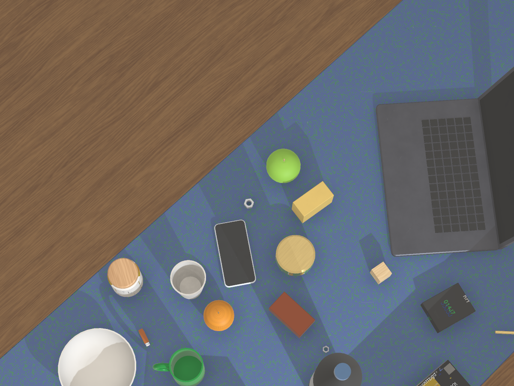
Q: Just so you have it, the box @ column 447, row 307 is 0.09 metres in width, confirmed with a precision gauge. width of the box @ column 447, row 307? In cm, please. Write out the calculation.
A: Actual size ≈ 9.0 cm (from the question)
So the width is 9.0 cm.
